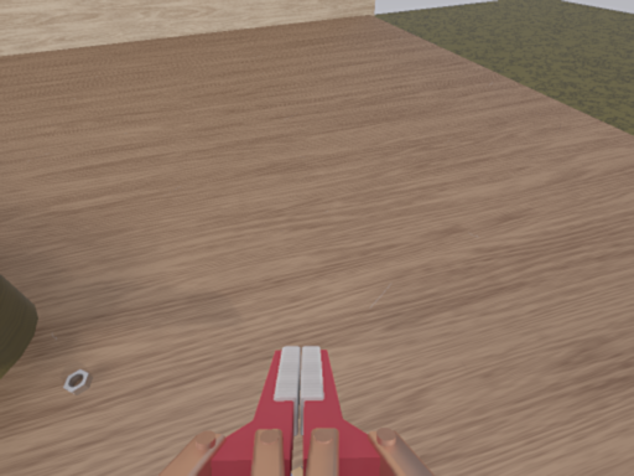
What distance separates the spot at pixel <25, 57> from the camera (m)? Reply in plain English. Looks like 0.641 m.
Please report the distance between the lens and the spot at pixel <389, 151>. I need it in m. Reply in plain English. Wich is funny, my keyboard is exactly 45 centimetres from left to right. It's roughly 0.314 m from the lens.
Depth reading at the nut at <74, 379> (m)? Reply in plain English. Looks like 0.163 m.
